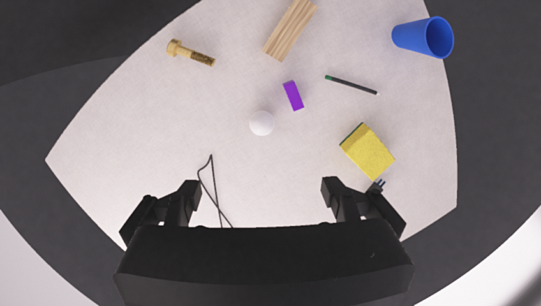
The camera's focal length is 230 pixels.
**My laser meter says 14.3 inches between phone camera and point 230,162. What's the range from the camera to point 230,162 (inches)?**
14.3 inches

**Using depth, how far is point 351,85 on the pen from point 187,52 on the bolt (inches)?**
9.2 inches

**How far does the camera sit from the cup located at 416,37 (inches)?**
8.5 inches

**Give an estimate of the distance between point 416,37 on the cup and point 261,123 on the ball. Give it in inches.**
9.2 inches

